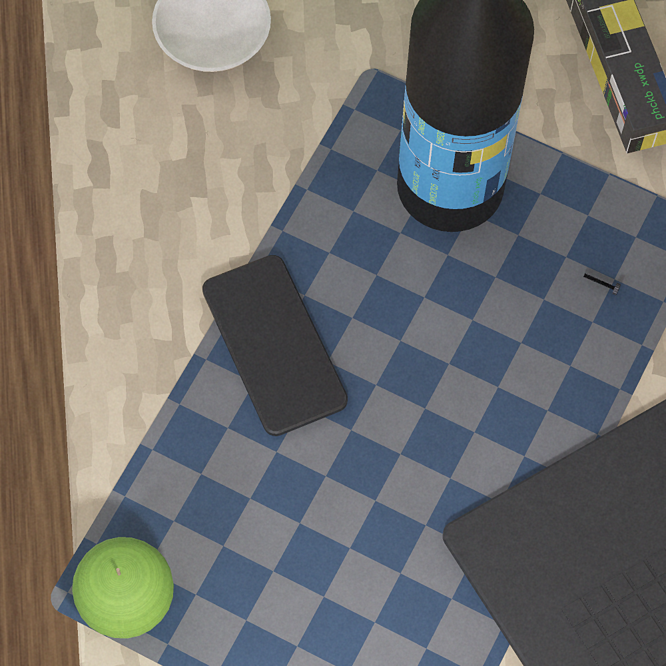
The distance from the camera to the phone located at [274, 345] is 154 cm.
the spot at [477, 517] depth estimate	148 cm
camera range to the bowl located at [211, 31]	166 cm
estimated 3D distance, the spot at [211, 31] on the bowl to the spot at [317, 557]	47 cm
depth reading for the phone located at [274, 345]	154 cm
